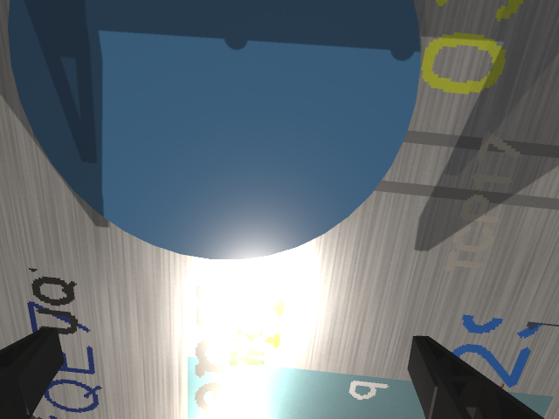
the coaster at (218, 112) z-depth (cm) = 10.8
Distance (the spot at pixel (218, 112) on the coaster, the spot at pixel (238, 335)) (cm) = 7.6
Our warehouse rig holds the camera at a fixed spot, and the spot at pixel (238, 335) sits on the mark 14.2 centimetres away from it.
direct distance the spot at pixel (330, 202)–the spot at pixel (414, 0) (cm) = 5.3
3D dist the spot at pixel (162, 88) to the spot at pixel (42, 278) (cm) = 7.7
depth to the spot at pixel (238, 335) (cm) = 14.2
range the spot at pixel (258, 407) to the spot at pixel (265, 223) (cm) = 7.7
